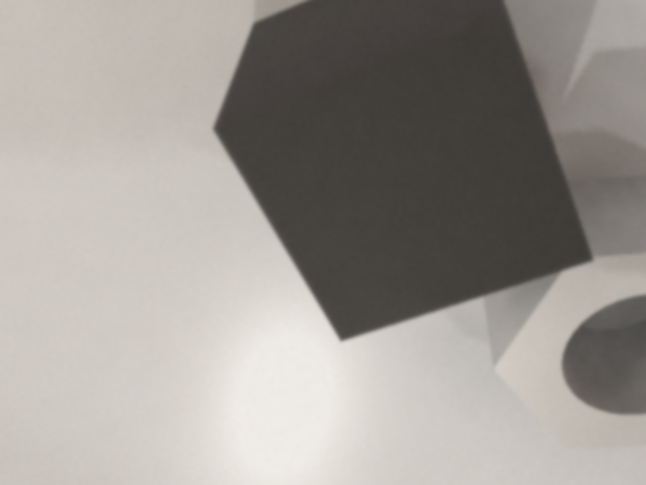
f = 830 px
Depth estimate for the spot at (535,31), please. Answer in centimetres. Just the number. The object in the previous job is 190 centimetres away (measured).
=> 11.5
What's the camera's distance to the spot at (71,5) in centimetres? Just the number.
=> 11.8
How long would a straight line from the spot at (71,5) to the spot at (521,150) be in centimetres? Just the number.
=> 6.7
